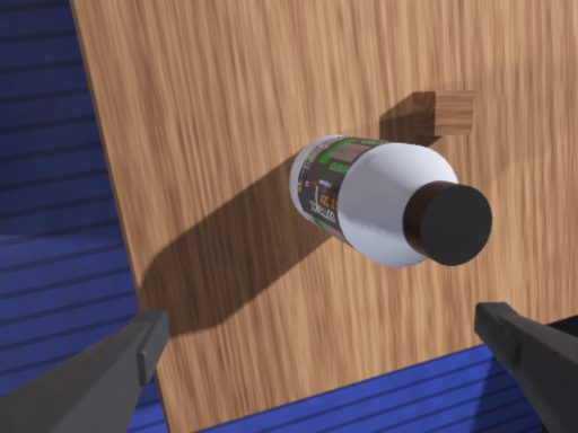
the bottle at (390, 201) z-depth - 20 cm.
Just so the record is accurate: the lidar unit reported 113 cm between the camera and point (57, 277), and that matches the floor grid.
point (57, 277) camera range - 113 cm.
